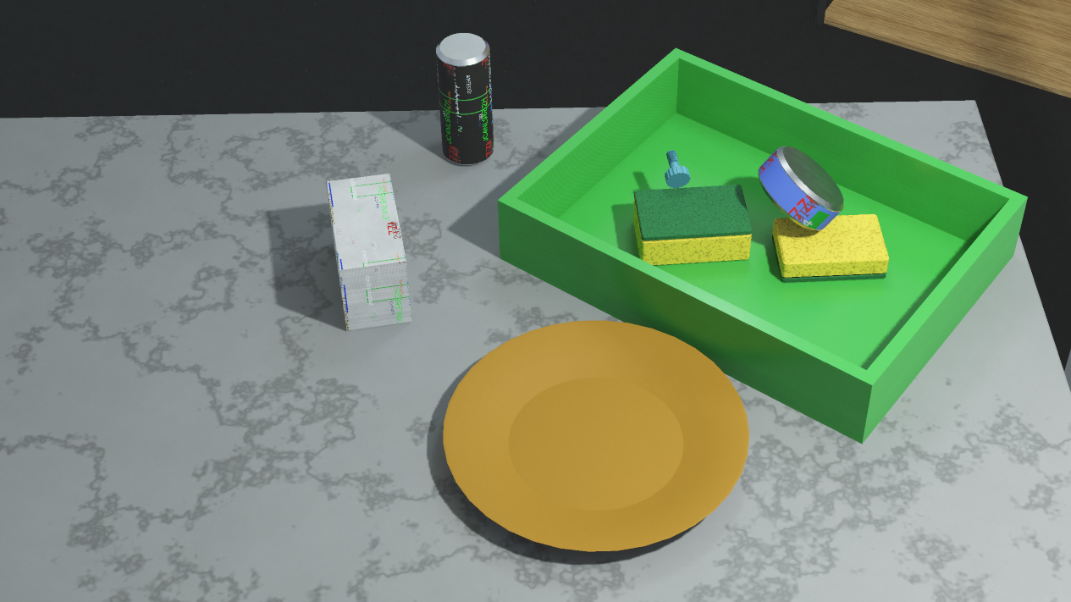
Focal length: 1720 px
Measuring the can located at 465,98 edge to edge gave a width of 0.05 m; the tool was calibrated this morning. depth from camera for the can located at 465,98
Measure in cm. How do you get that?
Physical size = 5.0 cm (as stated)
Endpoints: (439, 100), (491, 98)
Apparent size = √((491 − 439)² + (100 − 98)²) = 52 px
Distance = focal length × physical size ÷ apparent size = 1720 × 5.0 ÷ 52 = 165.4 cm
